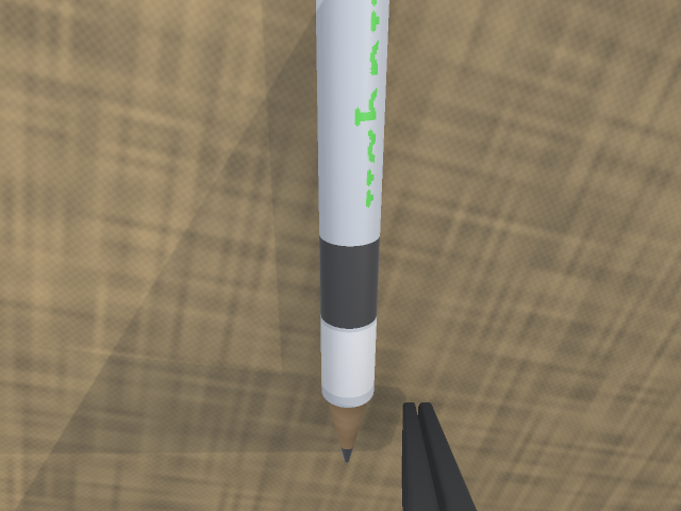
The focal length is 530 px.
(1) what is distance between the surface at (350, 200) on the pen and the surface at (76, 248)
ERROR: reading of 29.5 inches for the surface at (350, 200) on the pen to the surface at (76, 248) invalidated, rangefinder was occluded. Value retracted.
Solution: 1.6 inches.
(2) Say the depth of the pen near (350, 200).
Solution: 2.6 inches.
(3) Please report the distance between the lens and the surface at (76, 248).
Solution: 2.9 inches.
